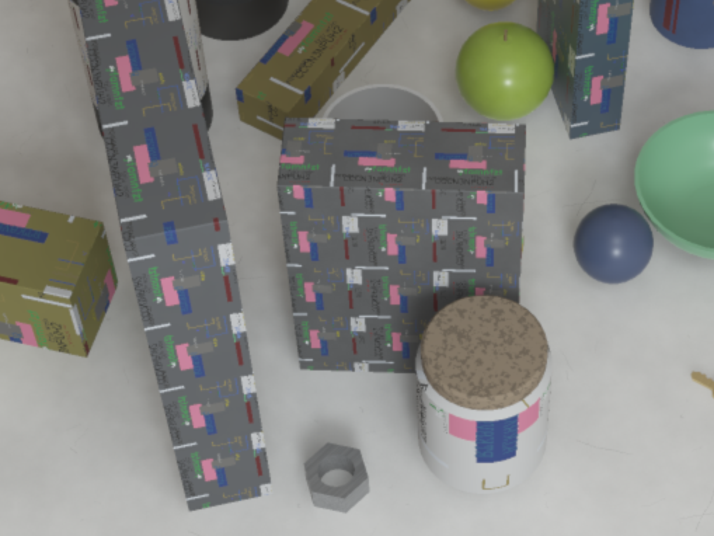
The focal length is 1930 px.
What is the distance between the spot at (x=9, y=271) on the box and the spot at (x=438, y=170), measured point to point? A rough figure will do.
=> ~32 centimetres
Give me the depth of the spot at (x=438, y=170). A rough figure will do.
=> ~117 centimetres
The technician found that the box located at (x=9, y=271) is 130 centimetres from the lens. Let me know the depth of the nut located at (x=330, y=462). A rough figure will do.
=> ~128 centimetres
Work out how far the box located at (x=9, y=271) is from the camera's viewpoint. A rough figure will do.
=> 130 centimetres
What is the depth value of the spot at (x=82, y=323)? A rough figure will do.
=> ~132 centimetres
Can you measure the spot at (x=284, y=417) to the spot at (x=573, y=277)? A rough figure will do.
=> ~23 centimetres
